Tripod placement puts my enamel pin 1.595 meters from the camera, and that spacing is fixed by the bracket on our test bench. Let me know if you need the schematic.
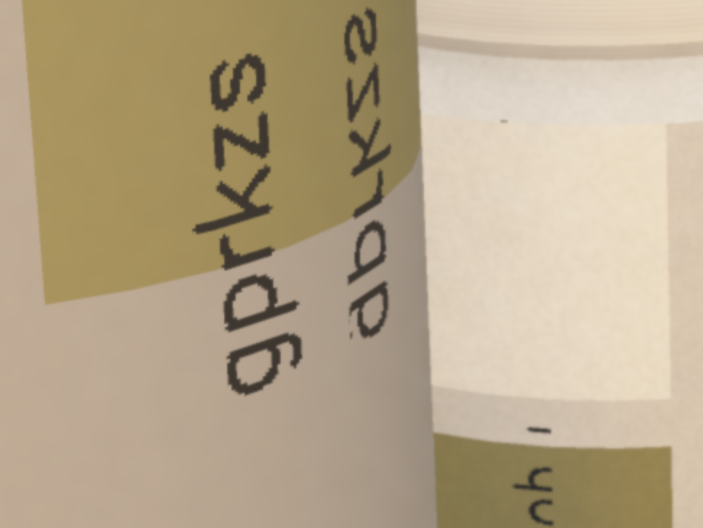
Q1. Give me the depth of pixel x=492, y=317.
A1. about 0.378 meters

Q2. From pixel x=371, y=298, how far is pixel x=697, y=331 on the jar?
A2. about 0.097 meters

